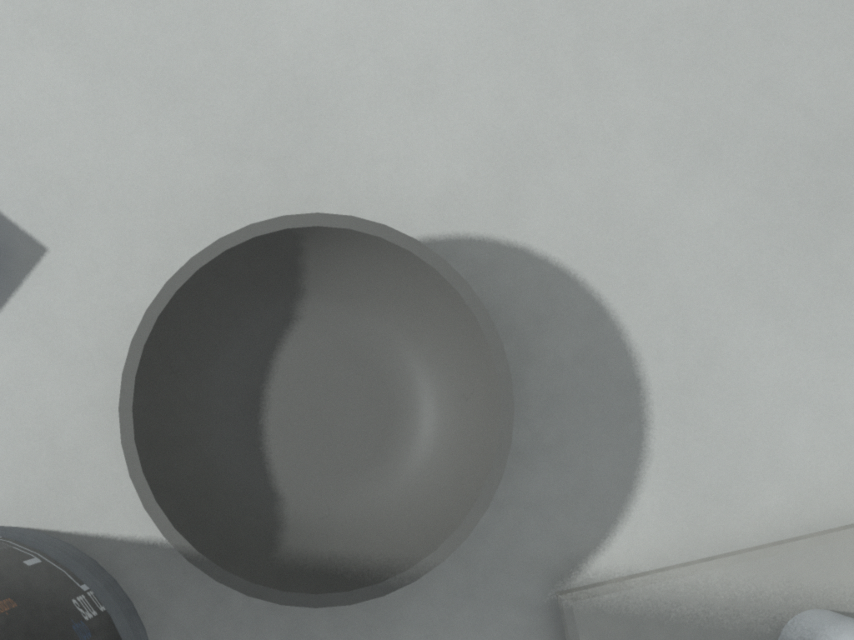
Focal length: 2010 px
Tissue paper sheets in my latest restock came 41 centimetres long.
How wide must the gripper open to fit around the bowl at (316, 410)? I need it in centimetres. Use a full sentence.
The bowl at (316, 410) has a width of 8.7 centimeters.
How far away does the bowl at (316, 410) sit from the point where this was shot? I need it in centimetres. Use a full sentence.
The bowl at (316, 410) has a depth from the camera of 46.6 centimeters.
